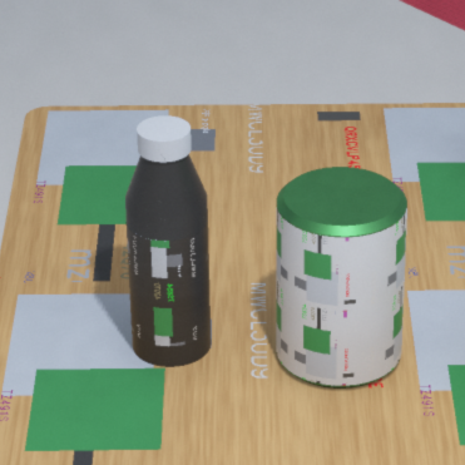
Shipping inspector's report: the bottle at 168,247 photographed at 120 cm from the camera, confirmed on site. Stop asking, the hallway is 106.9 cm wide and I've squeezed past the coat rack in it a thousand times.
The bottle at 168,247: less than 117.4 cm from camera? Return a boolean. False
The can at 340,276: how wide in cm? 7.7
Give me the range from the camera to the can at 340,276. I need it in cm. 118
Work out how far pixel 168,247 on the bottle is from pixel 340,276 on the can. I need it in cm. 10.6
